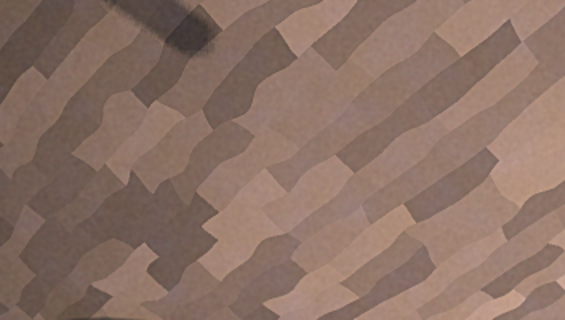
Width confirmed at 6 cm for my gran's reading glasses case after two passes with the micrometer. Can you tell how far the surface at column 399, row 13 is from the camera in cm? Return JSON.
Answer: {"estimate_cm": 16.8}
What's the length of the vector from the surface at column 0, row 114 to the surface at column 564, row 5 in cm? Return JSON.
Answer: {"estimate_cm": 22.4}
